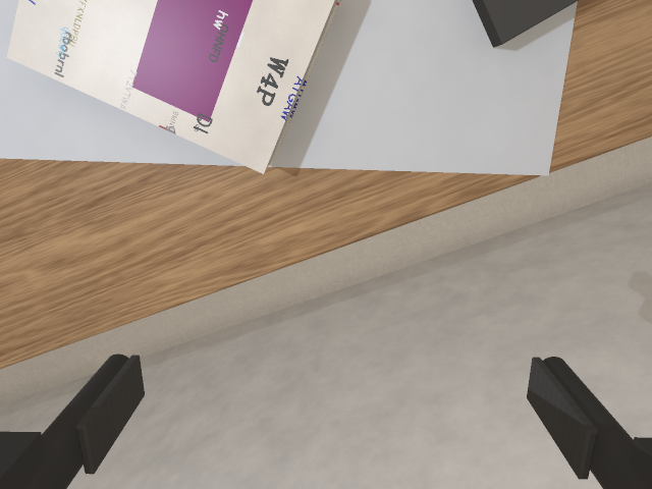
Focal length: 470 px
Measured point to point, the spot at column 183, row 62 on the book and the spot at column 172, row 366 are 977mm apart.
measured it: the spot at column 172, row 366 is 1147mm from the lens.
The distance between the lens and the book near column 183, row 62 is 308mm.
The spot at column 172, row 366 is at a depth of 1147mm.
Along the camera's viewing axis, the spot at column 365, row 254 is 1163mm out.
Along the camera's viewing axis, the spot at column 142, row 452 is 831mm out.
